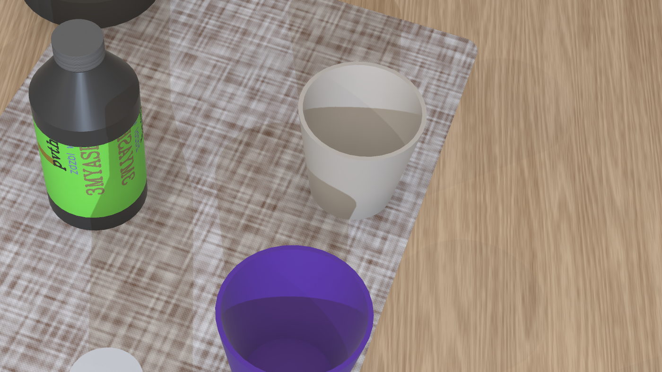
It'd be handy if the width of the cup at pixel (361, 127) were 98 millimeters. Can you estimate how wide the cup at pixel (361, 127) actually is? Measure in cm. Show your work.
Distance from the camera ≈ 75.8 cm
Edge pixels: (298, 111), (407, 163)
Size in pixels = √((407 − 298)² + (163 − 111)²) = 121 px
Focal length ≈ 1190 px
Real size = distance from the camera × size in pixels / focal length = 75.8 × 121 / 1190 = 7.7 cm
